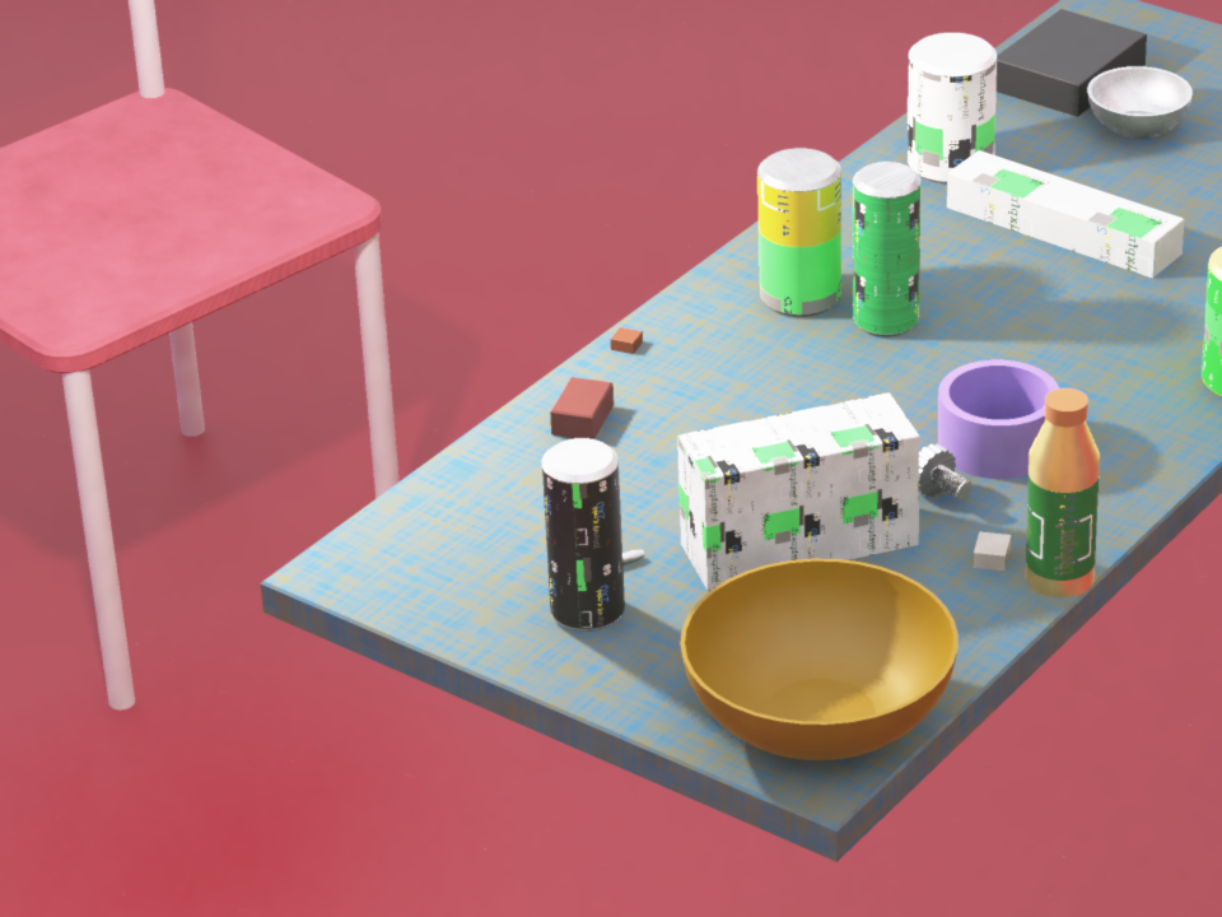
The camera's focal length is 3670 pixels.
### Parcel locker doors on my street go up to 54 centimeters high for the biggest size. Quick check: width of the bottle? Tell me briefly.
The true width of the bottle is 5 centimeters.

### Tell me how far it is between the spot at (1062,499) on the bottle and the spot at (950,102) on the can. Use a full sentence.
Measured in 3D, the distance from the spot at (1062,499) on the bottle to the spot at (950,102) on the can is 60 centimeters.

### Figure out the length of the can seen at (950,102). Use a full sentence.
The span of the can seen at (950,102) along its longest direction is 11 centimeters.

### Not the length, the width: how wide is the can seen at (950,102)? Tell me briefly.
The can seen at (950,102) has a width of 7 centimeters.

